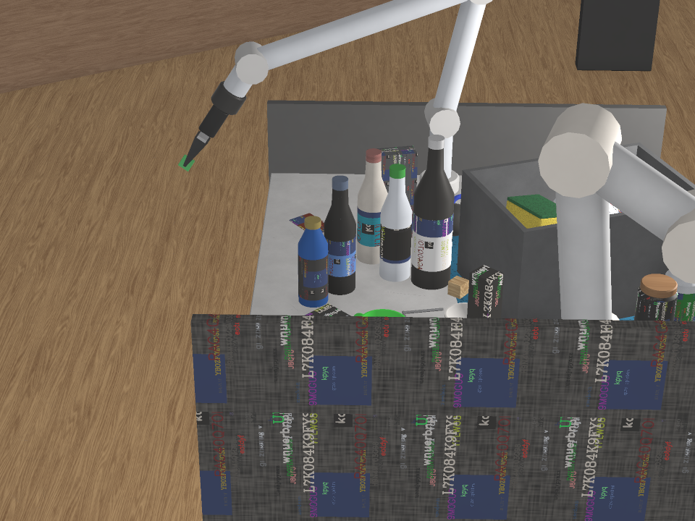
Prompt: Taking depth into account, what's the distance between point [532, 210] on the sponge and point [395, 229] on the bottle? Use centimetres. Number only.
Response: 27

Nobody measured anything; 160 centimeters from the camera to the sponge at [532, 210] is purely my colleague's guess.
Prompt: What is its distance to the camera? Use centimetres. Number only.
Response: 245

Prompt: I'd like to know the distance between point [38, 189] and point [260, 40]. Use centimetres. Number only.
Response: 166

